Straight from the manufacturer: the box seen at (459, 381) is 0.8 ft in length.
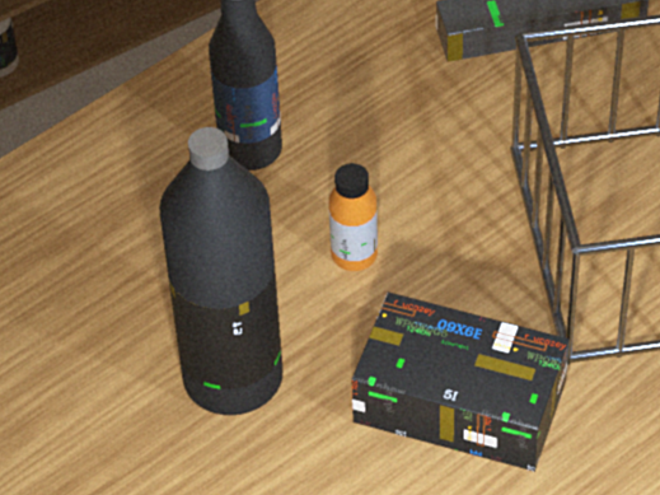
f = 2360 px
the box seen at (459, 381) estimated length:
0.8 ft
